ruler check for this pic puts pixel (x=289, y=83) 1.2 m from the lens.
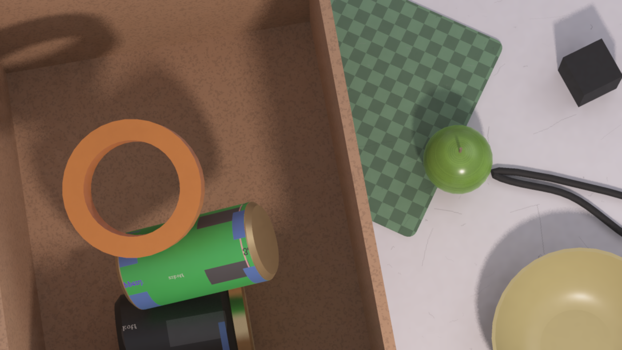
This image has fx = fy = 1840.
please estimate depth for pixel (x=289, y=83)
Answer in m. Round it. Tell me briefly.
The depth at pixel (x=289, y=83) is 1.2 m.
